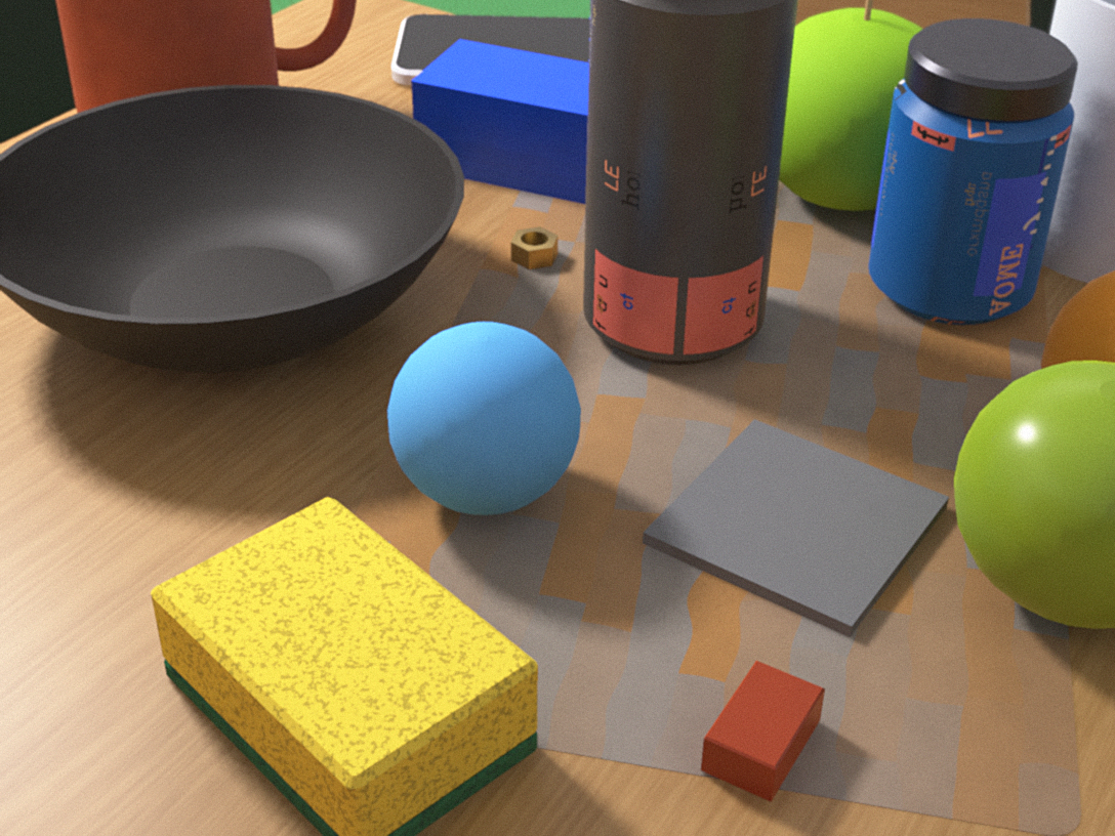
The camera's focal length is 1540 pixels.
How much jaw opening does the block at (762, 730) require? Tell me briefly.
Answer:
Somewhere near 0.022 m.
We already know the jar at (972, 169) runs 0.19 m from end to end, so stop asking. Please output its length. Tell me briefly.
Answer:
0.19 m end to end.
